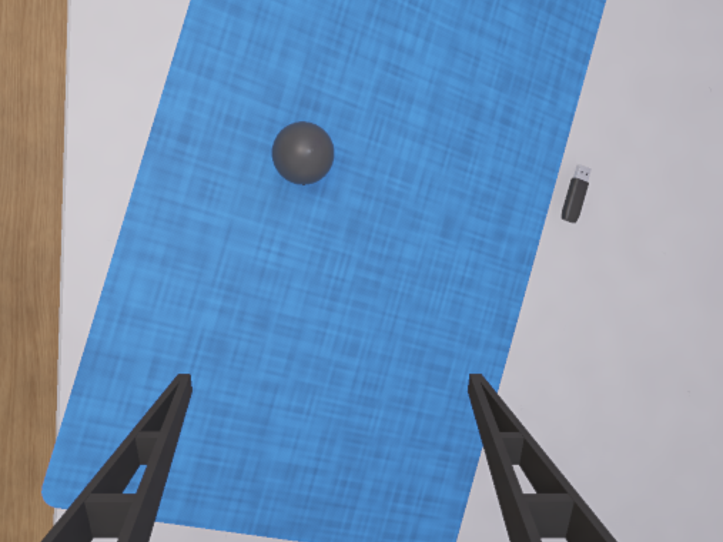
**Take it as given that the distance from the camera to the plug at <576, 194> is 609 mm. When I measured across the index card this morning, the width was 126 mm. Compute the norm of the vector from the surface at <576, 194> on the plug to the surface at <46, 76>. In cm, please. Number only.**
111.9

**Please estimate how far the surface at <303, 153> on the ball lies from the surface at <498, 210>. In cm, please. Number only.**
21.5

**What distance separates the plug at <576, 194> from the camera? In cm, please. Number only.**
60.9

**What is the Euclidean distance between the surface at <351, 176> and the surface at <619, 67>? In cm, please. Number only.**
30.8

